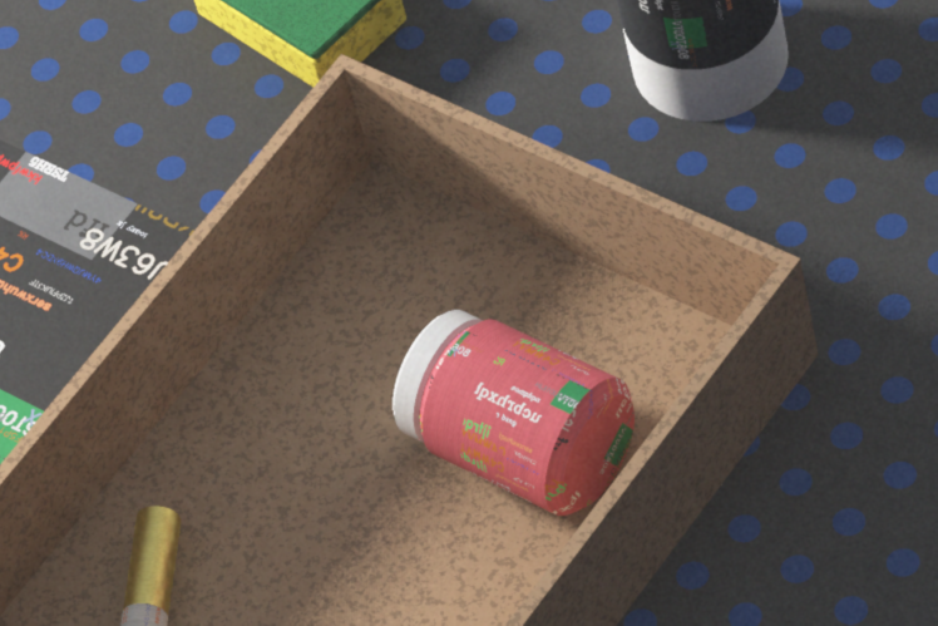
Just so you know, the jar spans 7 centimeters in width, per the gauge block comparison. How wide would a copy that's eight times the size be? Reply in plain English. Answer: That would be 56 centimeters.
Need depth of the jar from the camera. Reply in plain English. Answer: That's 222 centimeters.
